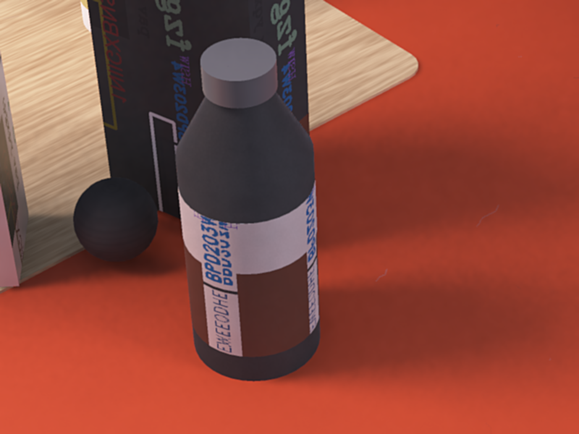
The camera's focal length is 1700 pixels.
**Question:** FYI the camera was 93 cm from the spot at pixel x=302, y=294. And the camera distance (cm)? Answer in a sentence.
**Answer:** That's 93 centimetres.

